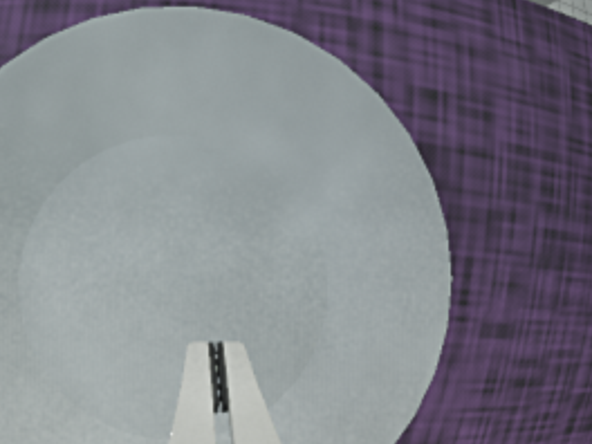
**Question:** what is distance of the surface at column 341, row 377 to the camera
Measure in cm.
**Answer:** 20cm

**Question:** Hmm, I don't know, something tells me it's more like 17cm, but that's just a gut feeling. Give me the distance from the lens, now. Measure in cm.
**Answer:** 20cm

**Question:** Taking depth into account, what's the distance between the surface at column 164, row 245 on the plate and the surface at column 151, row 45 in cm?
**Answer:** 8cm

